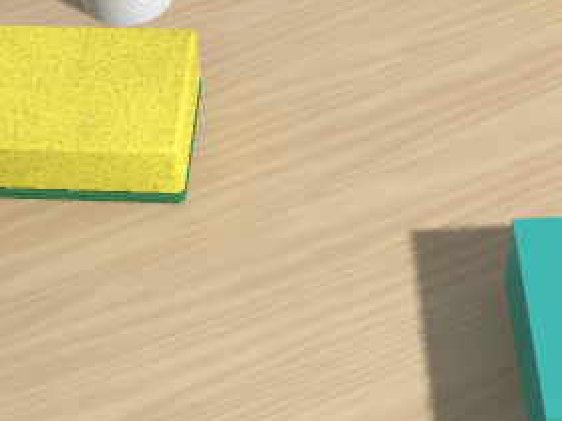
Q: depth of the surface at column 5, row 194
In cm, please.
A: 66
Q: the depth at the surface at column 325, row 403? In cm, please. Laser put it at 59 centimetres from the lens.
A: 59
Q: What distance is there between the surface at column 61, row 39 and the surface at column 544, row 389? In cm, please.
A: 25.7
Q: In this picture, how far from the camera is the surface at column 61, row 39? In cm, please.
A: 66.9
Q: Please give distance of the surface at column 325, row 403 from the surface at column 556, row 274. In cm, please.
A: 9.7
